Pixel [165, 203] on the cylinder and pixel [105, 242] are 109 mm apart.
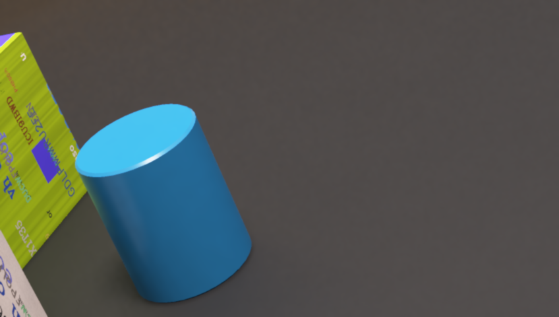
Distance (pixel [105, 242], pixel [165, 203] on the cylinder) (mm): 109
